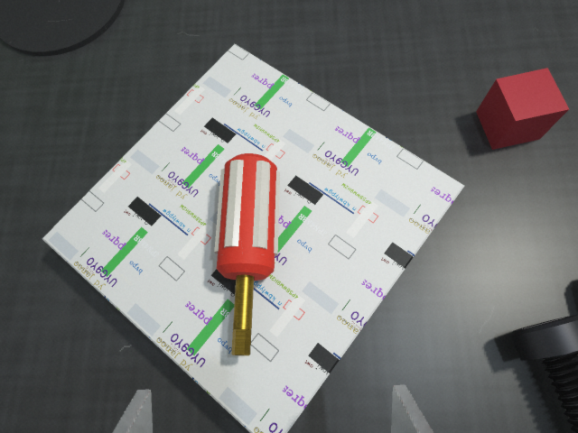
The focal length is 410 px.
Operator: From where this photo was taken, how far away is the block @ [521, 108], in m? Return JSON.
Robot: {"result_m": 0.203}
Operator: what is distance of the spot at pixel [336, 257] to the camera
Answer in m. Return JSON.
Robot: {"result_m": 0.19}
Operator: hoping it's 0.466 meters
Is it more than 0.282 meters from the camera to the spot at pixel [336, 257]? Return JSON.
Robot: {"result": false}
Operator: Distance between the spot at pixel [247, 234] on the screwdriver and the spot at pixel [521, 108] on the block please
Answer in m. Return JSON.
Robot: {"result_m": 0.148}
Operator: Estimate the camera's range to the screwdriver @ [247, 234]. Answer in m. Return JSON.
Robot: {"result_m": 0.17}
